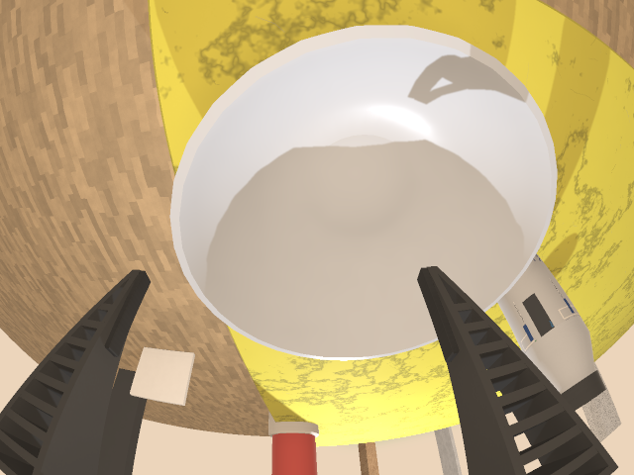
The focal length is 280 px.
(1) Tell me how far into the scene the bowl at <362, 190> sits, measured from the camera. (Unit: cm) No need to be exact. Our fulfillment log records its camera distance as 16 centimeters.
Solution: 16 centimeters.
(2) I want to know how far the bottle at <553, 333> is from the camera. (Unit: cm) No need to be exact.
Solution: 13 centimeters.
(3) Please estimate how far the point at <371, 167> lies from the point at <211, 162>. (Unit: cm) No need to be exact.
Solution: 9 centimeters.
